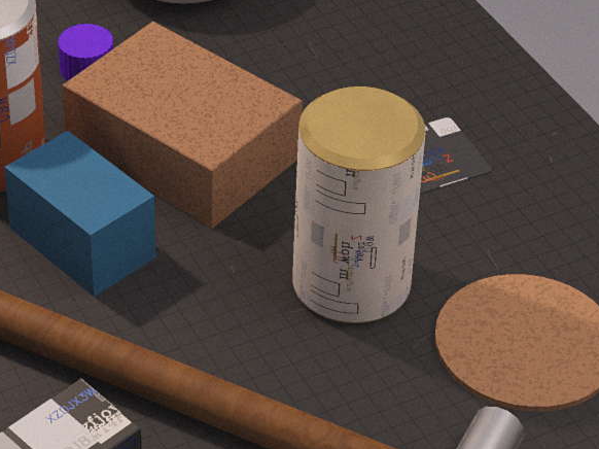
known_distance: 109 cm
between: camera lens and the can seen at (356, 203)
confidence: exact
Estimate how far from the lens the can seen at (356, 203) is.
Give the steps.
Depth = 109.0 cm (from the question)
There's nothing to calculate: the depth is 109.0 cm.
